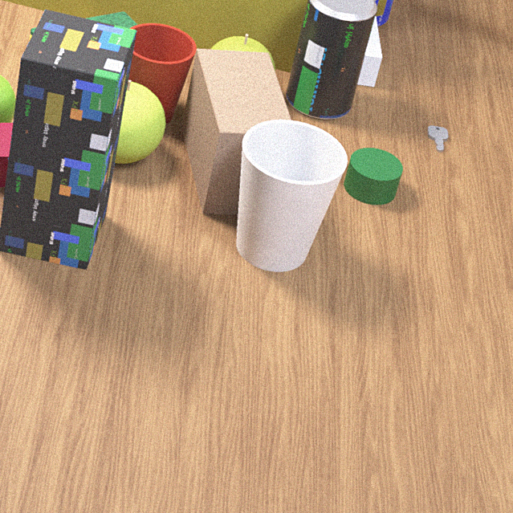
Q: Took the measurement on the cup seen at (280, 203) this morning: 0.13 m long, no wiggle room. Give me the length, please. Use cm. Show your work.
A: True size = 13.0 cm, as given
Answer: 13.0 cm
